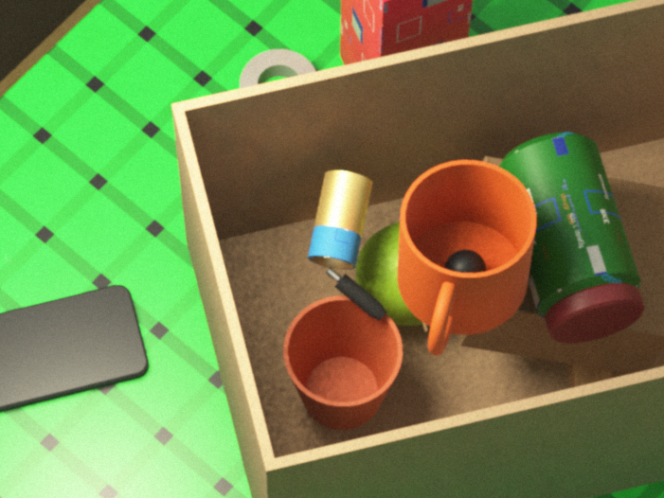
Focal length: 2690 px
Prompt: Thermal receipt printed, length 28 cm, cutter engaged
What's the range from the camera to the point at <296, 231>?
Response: 196 cm.

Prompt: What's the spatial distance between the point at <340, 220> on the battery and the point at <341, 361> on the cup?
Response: 14 cm.

